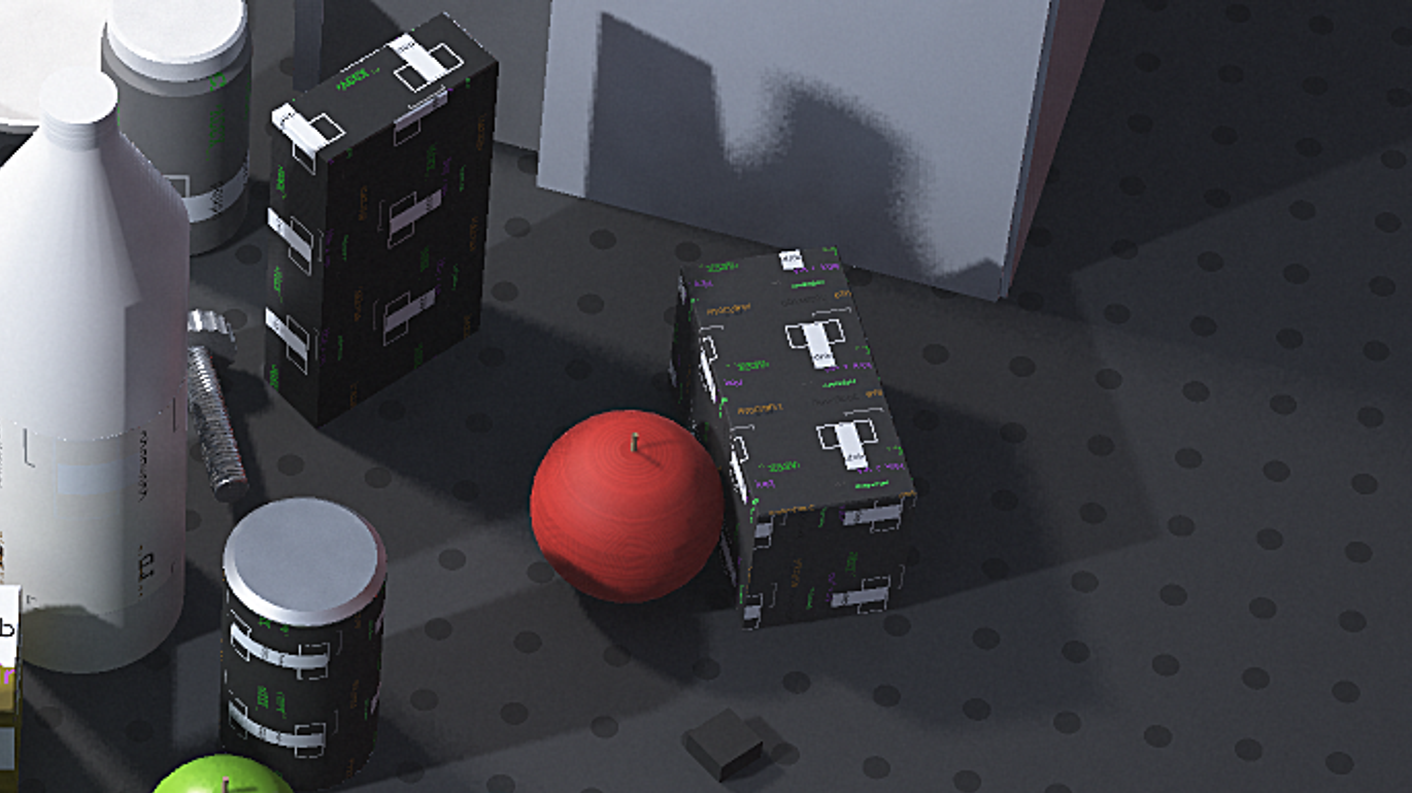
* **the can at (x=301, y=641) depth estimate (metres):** 2.53
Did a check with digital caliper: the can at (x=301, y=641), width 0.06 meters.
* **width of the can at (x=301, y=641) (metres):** 0.06
